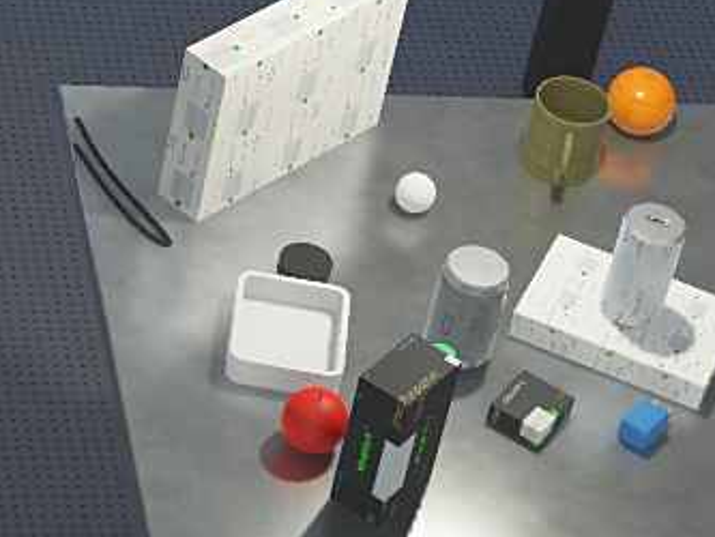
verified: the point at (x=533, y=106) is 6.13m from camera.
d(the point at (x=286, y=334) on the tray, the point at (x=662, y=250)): 0.55m
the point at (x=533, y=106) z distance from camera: 6.13m
